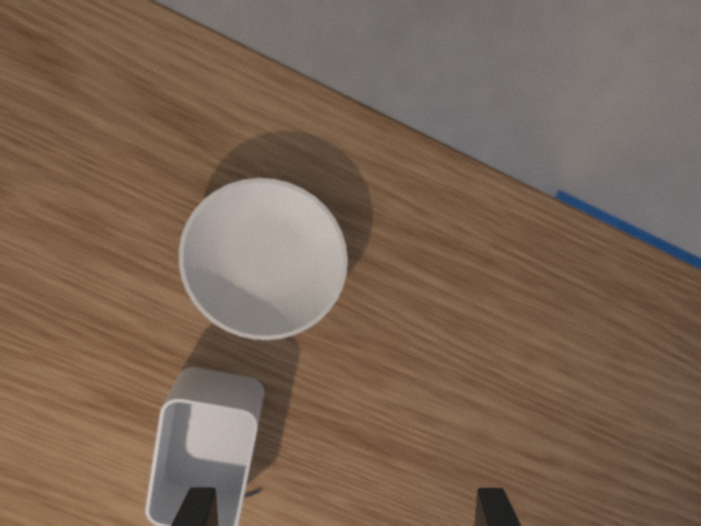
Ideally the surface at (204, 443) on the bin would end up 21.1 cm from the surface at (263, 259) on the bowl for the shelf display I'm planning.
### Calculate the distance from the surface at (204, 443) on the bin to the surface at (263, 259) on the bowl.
around 16.3 cm

